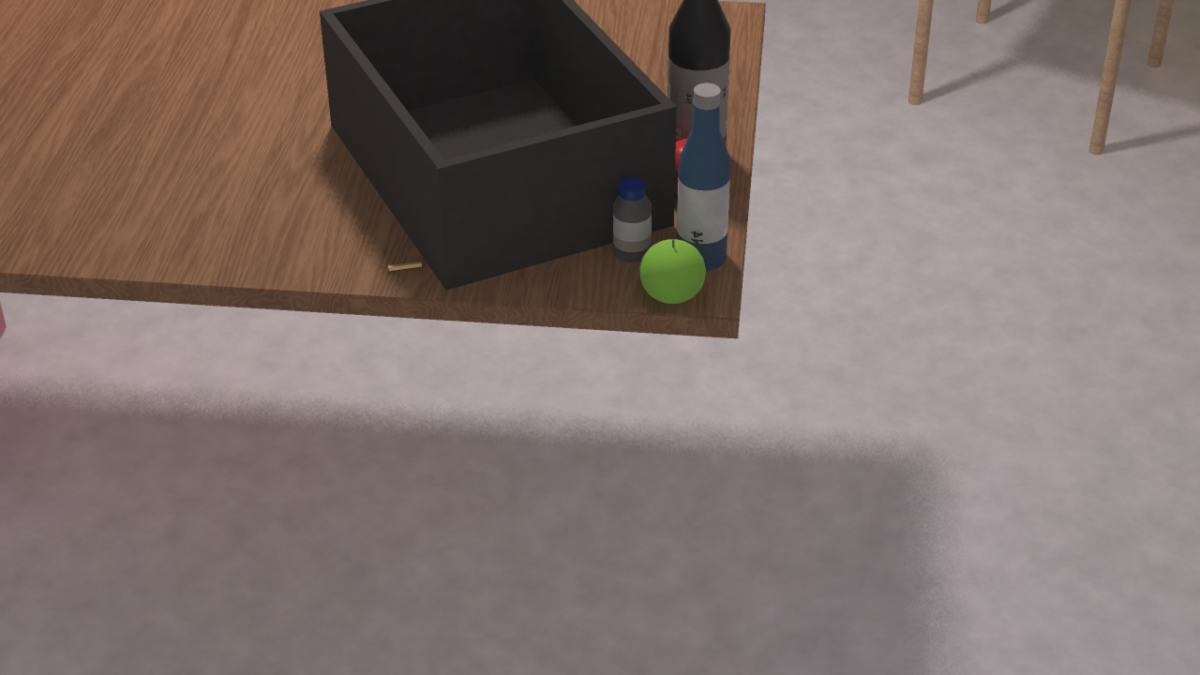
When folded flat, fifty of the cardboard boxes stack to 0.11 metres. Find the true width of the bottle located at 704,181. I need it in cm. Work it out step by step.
Distance ≈ 227.2 cm
Opposite edges: (678, 176), (729, 177)
Size in pixels = √((729 - 678)² + (177 - 176)²) = 51 px
Focal length ≈ 1980 px
Actual size = distance × size in pixels / focal length = 227.2 × 51 / 1980 = 5.9 cm
